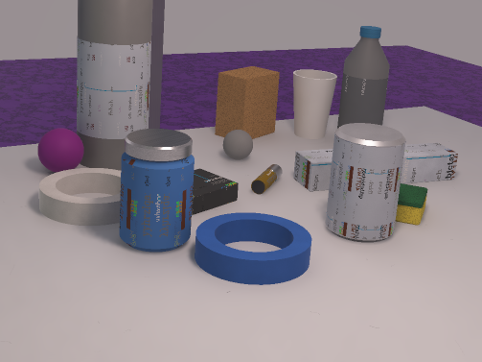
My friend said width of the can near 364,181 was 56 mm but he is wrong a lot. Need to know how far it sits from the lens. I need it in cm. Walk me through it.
Physical size ≈ 7.1 cm
Opposite edges: (330, 178), (398, 187)
Size in the image = √((398 − 330)² + (187 − 178)²) = 69 px
Focal length ≈ 790 px
Depth = focal length × physical size ÷ size in the image = 790 × 7.1 ÷ 69 = 81.3 cm
